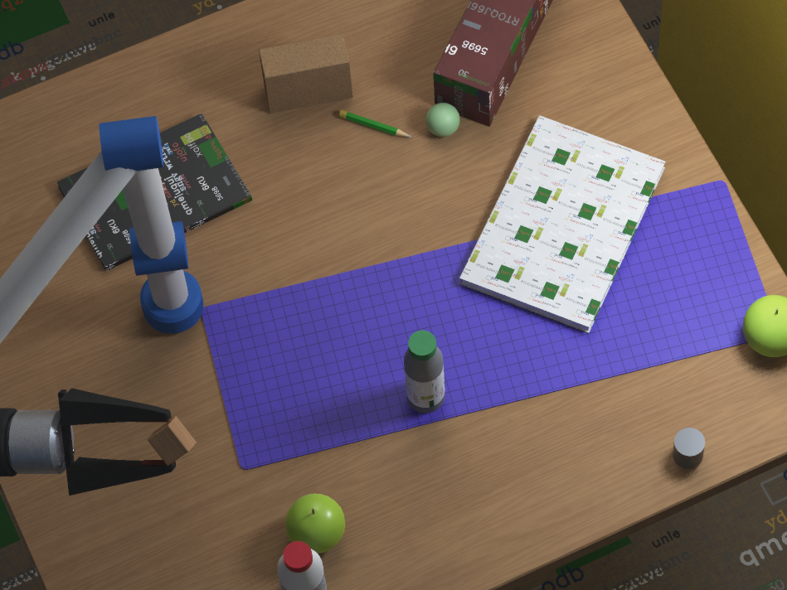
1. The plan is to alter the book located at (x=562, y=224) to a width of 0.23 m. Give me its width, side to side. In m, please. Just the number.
0.16
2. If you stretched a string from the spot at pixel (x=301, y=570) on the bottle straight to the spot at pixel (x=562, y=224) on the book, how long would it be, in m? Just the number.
0.54
